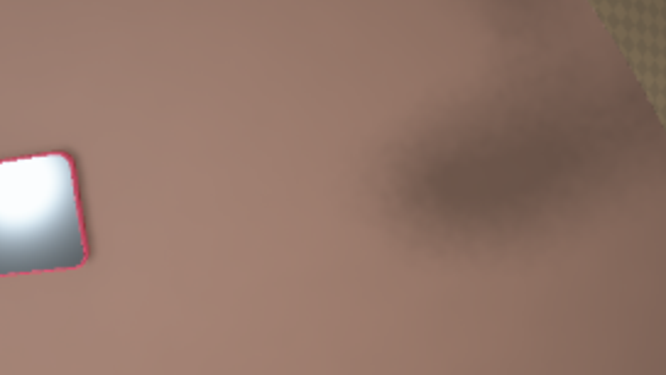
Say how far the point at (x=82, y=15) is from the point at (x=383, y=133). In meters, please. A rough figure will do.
0.19m
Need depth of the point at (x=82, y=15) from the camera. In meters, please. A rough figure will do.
0.27m
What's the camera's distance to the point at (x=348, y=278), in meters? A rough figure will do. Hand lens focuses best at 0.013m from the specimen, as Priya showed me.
0.33m
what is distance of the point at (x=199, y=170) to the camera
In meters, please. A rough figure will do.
0.3m
